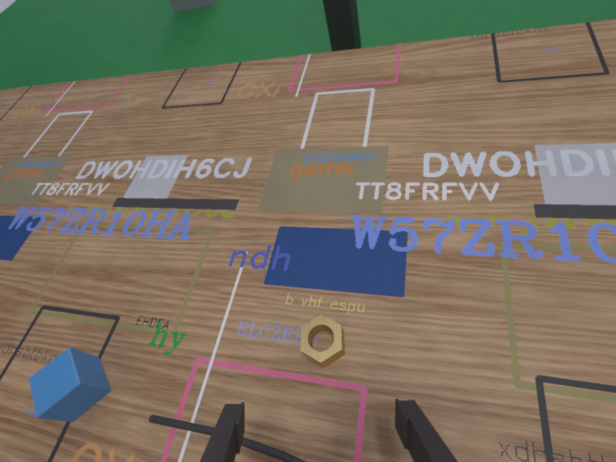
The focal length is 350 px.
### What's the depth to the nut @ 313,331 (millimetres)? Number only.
225

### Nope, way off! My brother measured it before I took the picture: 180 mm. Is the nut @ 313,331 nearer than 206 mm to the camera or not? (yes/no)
Yes.

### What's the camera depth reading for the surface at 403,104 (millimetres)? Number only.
266

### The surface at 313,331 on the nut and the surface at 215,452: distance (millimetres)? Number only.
92

